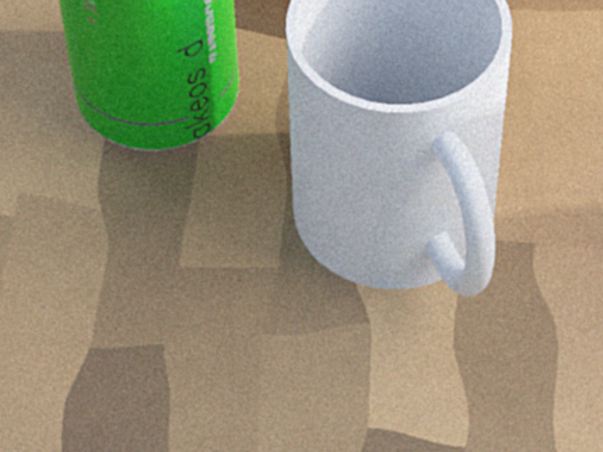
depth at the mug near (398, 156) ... 69 cm
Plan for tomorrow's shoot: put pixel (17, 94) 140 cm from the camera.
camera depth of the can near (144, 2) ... 72.2 cm
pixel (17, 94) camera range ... 81.6 cm
